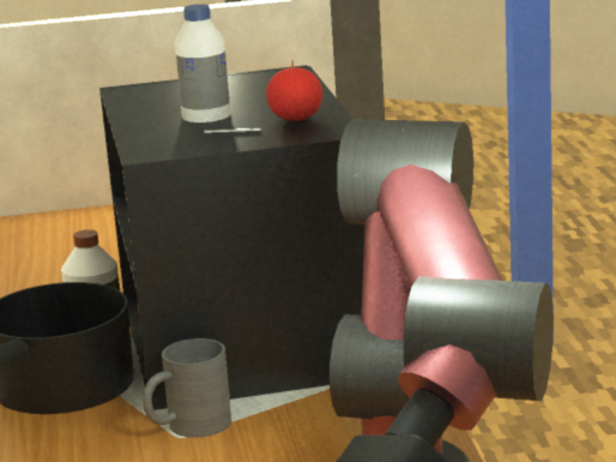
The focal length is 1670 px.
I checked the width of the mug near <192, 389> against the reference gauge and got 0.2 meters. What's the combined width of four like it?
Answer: 0.8 meters
